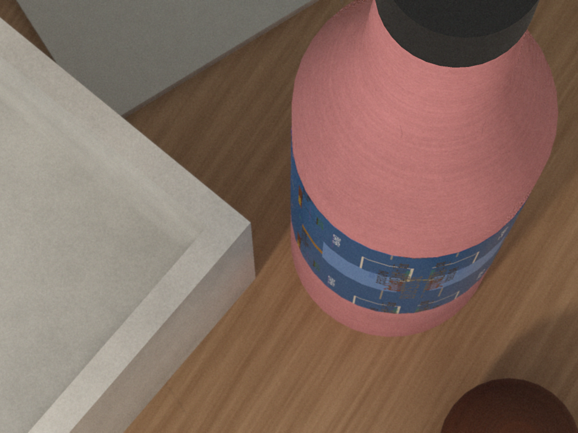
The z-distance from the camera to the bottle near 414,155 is 374 millimetres.
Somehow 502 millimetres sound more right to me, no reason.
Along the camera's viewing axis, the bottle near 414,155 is 374 millimetres out.
